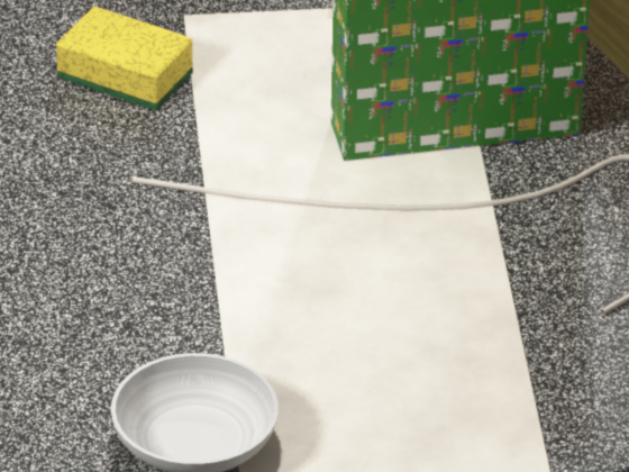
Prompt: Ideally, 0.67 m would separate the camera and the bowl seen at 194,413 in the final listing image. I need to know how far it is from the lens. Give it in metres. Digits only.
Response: 2.72

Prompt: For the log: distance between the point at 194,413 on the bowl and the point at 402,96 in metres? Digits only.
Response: 0.35

